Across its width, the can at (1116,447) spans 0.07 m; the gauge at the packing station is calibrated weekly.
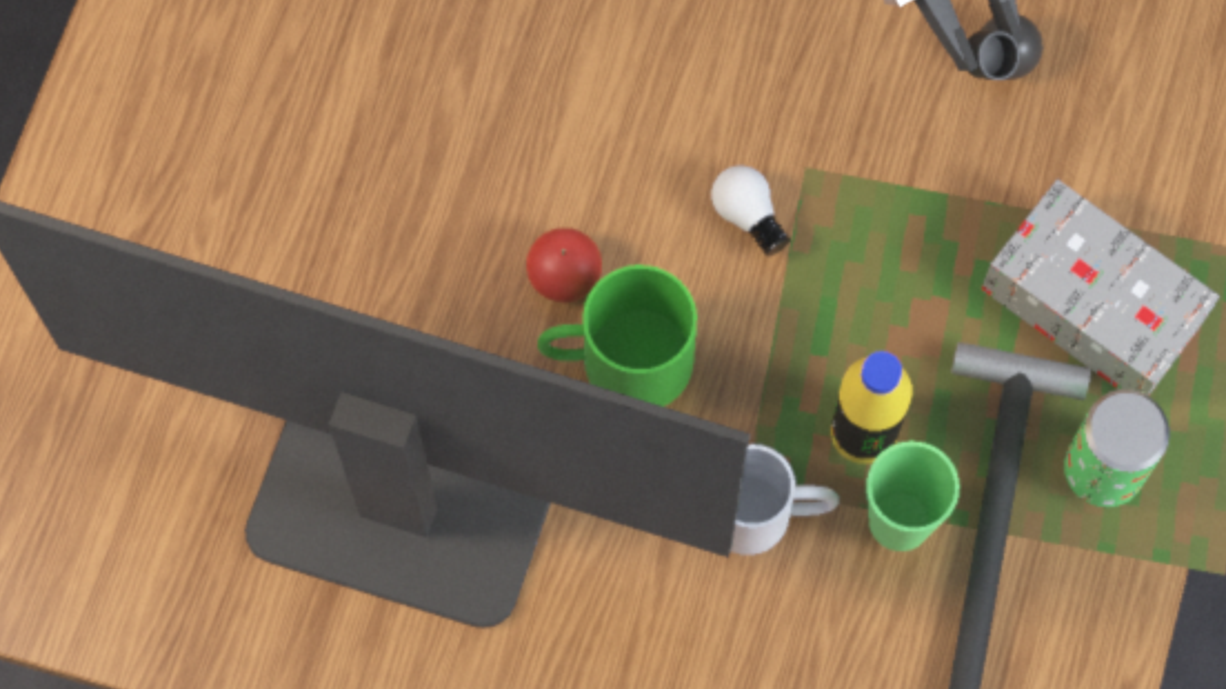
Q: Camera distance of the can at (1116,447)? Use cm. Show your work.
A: Physical span ≈ 7.0 cm, as given
Edge pixels: (1082, 426), (1148, 470)
Span in pixels = √((1148 − 1082)² + (470 − 426)²) = 79 px
Focal length ≈ 2950 px
Depth = focal length × physical span / span in pixels = 2950 × 7.0 / 79 = 261.4 cm
